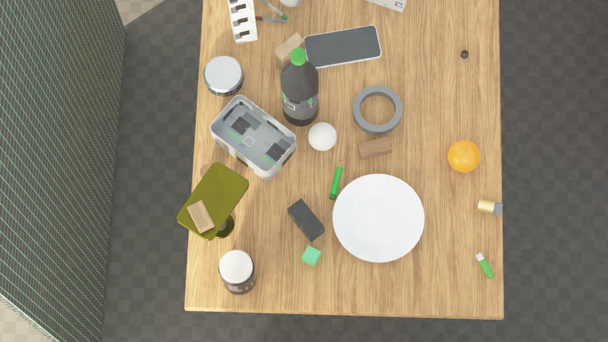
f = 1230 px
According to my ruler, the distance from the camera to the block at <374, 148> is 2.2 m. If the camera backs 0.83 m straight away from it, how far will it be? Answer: It works out to 3.03 m.
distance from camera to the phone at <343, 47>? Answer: The camera is 2.28 m from the phone at <343, 47>.
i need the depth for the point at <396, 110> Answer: The depth is 2.22 m.
